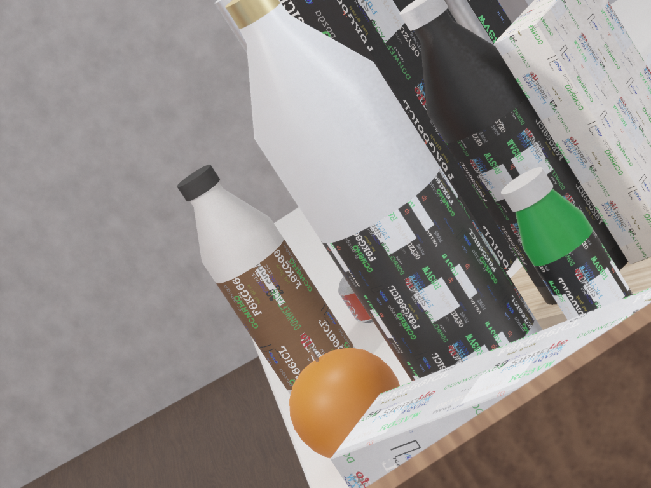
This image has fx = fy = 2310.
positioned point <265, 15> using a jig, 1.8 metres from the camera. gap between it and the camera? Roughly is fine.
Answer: 1.8 metres
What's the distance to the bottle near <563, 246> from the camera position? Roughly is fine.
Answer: roughly 1.8 metres
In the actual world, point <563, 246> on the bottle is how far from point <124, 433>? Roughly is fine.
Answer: roughly 5.1 metres
